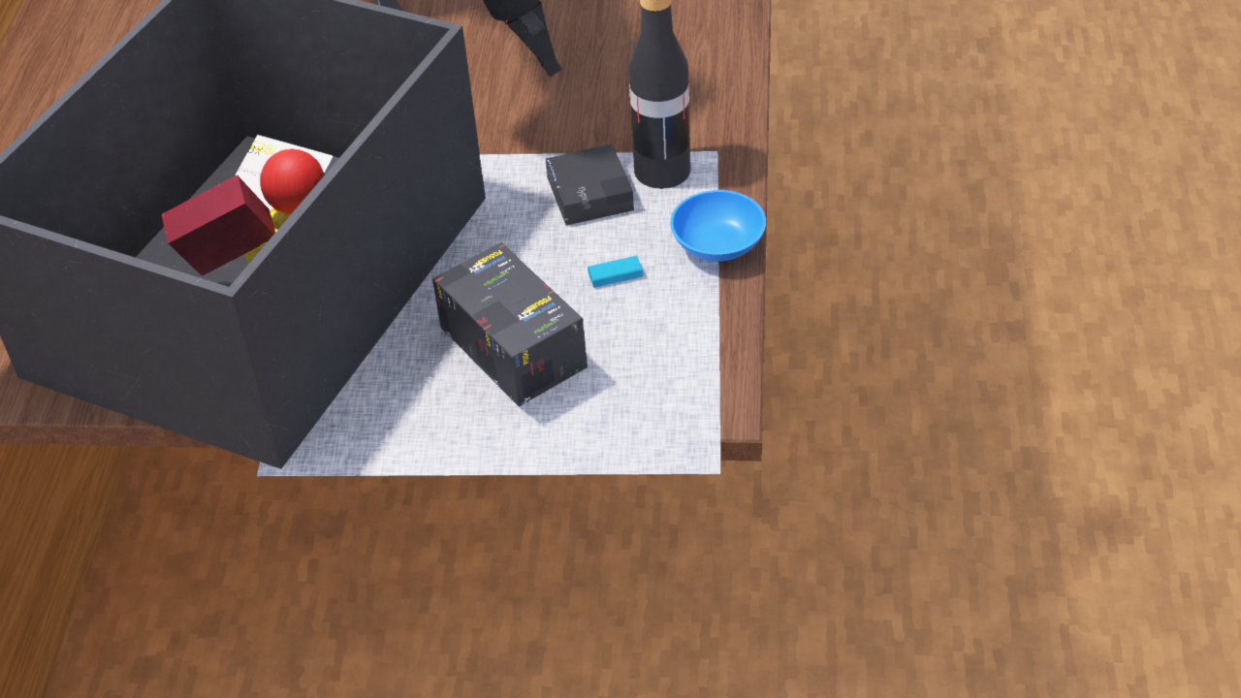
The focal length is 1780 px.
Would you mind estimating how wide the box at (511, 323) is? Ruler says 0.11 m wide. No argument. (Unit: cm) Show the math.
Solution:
True span = 11.0 cm, as given
No estimate is needed, so the answer is 11.0 cm.
